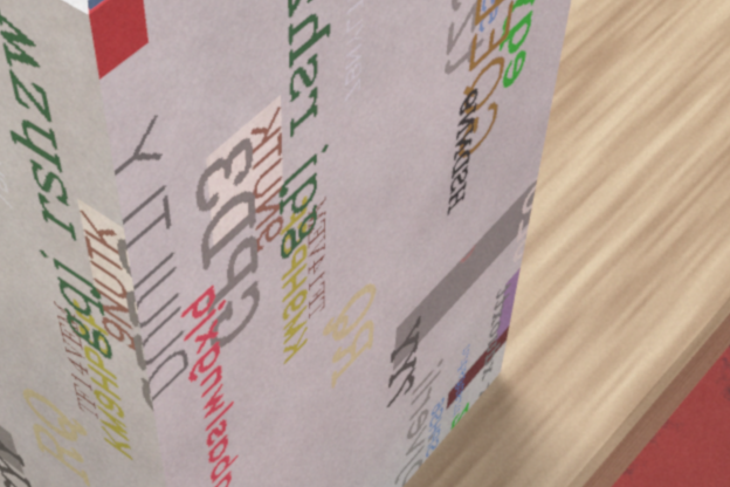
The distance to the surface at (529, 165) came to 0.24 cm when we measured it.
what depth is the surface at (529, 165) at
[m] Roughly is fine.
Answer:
That 0.24 cm doesn't fit this picture. I'd estimate 0.24 m.
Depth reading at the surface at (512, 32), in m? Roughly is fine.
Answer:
about 0.21 m
